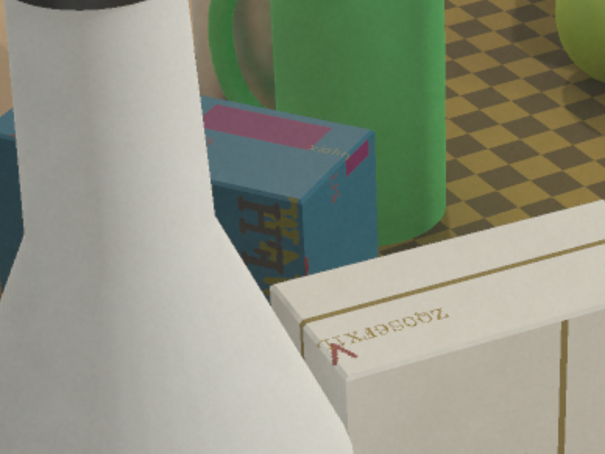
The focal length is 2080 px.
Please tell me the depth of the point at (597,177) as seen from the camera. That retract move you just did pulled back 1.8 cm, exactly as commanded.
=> 84.7 cm.
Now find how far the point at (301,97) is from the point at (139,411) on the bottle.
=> 44.5 cm.
